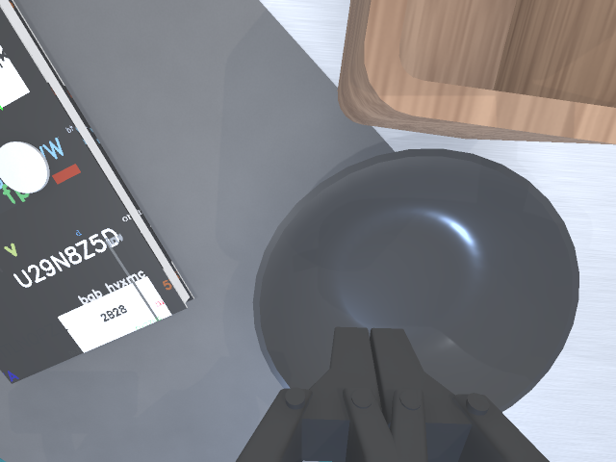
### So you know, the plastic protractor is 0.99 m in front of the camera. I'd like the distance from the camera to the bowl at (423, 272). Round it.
0.18 m.

